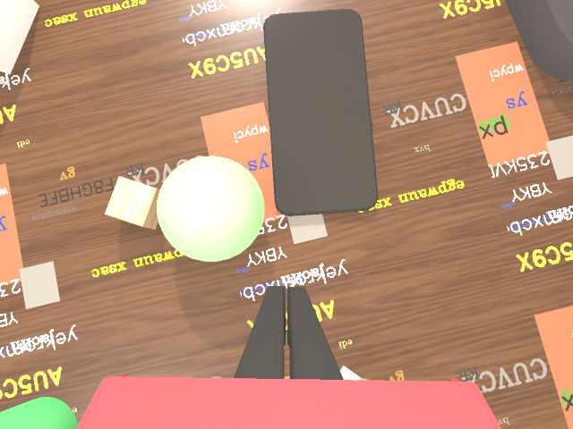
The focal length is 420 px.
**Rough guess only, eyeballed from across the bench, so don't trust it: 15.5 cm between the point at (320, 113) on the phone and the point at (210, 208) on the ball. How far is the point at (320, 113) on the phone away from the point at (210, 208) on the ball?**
11.5 cm

